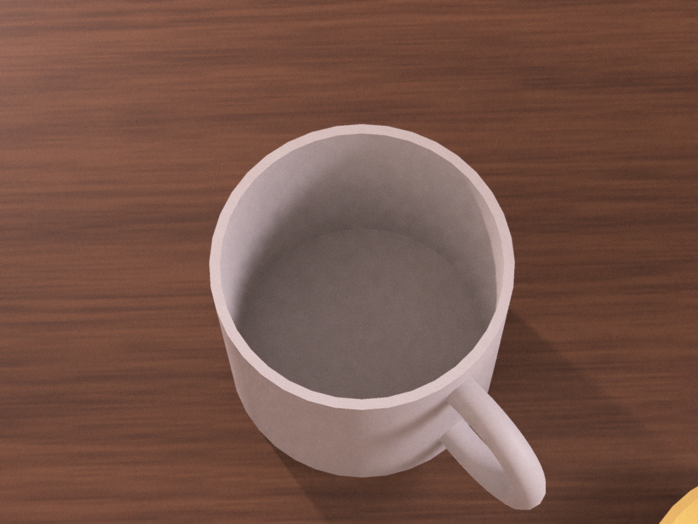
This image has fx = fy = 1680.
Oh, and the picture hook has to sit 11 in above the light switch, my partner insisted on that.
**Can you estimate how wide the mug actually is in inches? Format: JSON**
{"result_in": 3.2}

